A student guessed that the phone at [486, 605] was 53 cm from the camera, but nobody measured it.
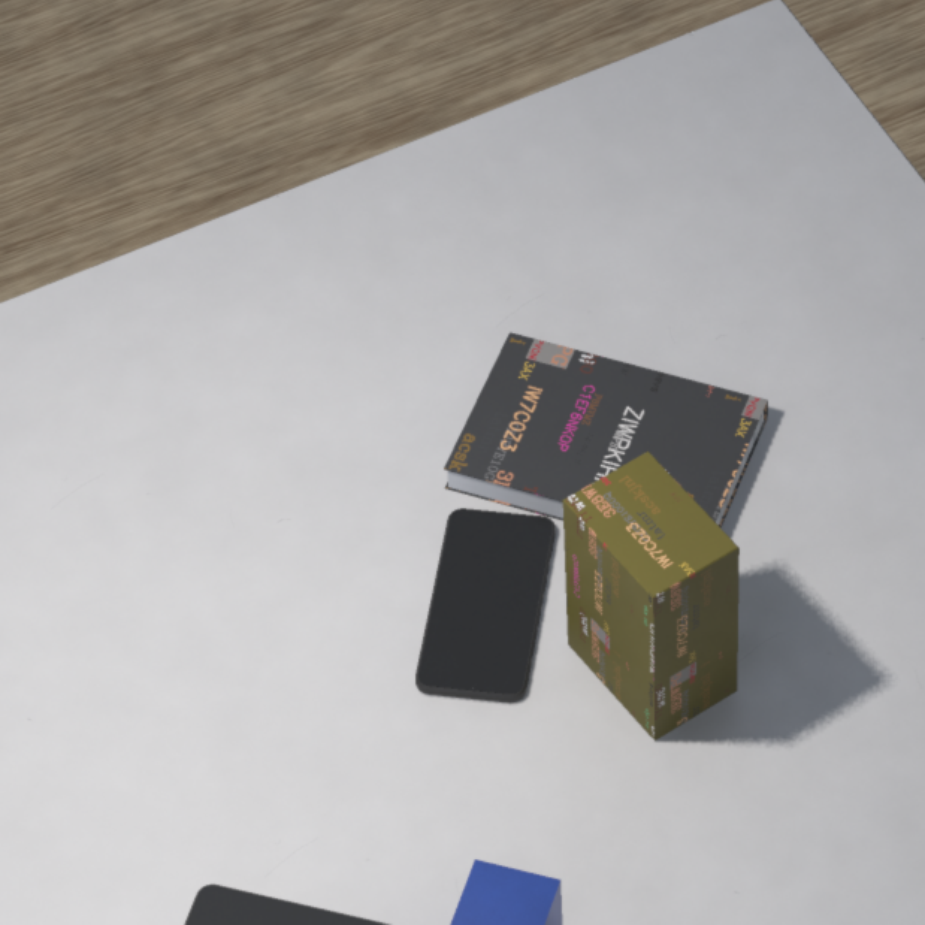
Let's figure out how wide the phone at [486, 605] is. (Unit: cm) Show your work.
Depth ≈ 284.1 cm
Edges: (433, 595), (540, 615)
Size in the image = √((540 − 433)² + (615 − 595)²) = 109 px
Focal length ≈ 4370 px
True size = depth × size in the image ÷ focal length = 284.1 × 109 ÷ 4370 = 7.1 cm
